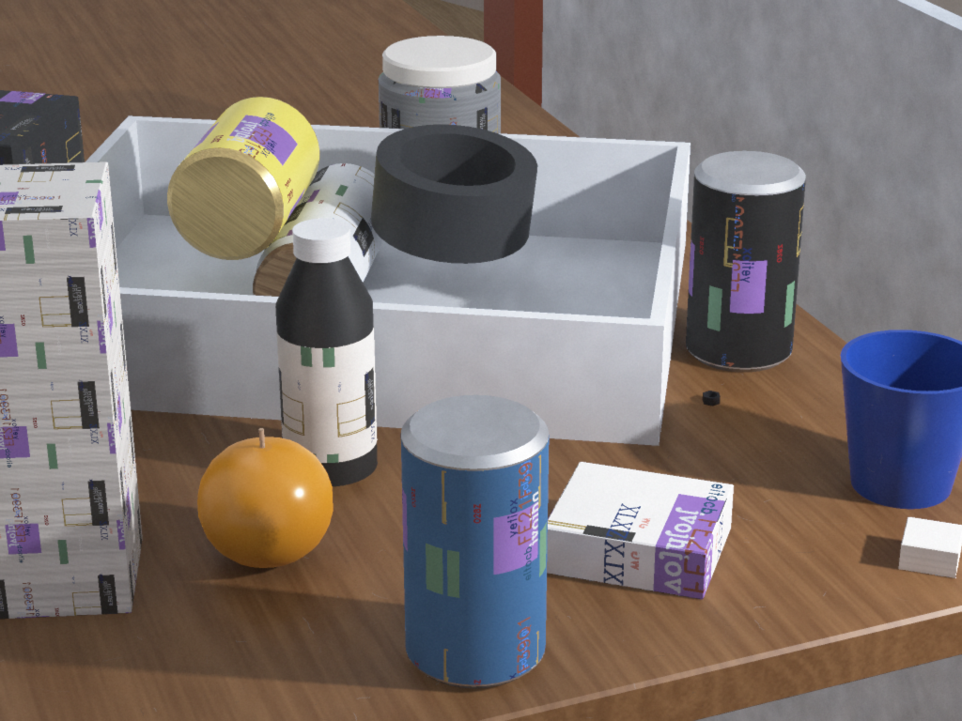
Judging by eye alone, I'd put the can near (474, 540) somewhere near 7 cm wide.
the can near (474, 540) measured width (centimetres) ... 6.5
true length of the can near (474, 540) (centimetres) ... 13.3
